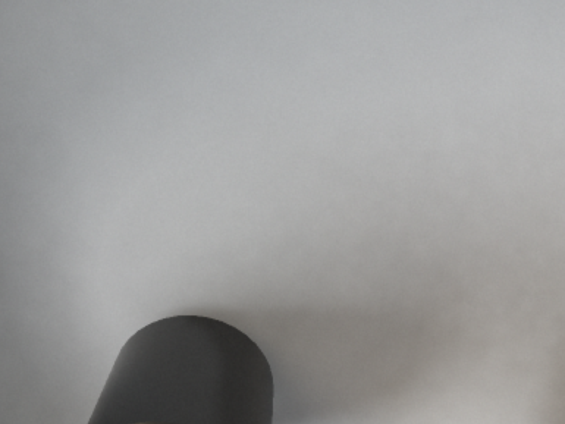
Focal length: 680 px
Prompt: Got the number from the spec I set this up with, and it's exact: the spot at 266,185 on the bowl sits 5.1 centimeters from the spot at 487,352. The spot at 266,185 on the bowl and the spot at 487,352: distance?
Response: 5.1 centimeters

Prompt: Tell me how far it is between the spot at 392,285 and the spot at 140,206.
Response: 4.7 centimeters

